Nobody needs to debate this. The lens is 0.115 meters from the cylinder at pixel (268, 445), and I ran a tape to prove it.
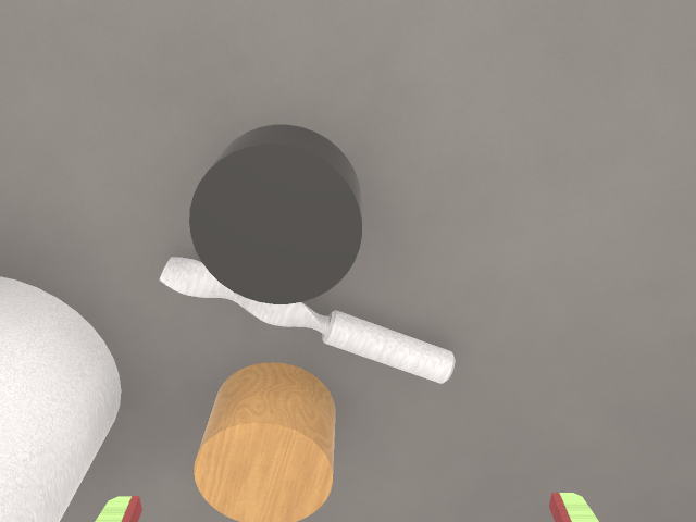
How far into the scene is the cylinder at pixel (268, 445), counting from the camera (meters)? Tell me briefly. Relative to the camera, the cylinder at pixel (268, 445) sits at a depth of 0.115 meters.
